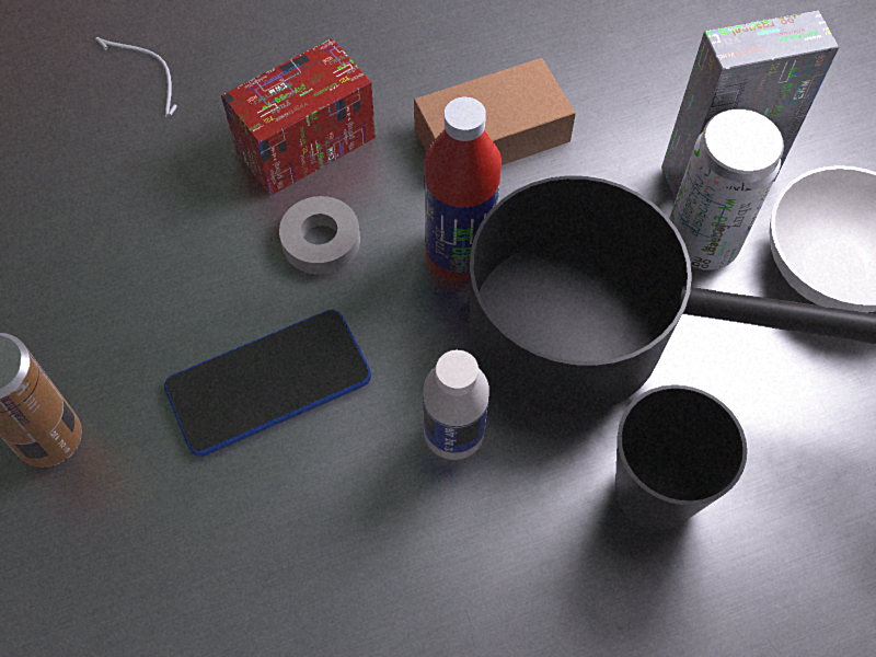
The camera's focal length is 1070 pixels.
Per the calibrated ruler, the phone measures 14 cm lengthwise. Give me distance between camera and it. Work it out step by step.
Physical span = 14.0 cm (as stated)
Endpoints: (176, 420), (356, 343)
Span in the image = √((356 − 176)² + (420 − 343)²) = 196 px
Distance = focal length × physical span / span in the image = 1070 × 14.0 / 196 = 76.4 cm
